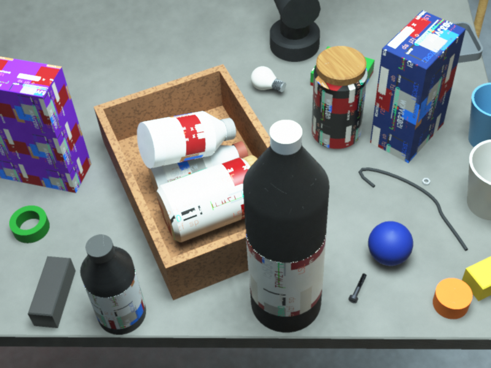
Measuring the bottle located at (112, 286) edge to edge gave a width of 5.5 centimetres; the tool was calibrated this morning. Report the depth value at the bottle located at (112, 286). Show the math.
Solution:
Actual size = 5.5 cm (given)
Endpoints: (87, 292), (136, 276)
Apparent size = sqrt((136 - 87)^2 + (292 - 276)^2) = 52 px
Focal length: about 750 px
Distance = focal length * actual size / apparent size = 750 * 5.5 / 52 = 79.3 cm
